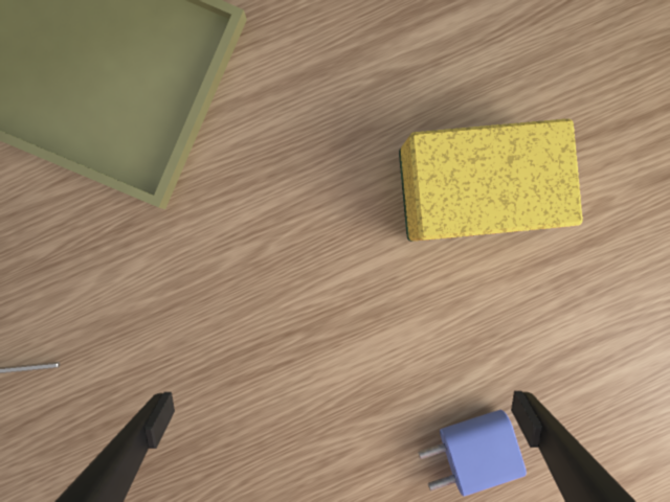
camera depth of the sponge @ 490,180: 23.3cm
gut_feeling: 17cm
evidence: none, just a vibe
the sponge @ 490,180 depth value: 23.3cm
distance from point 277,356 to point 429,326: 9.1cm
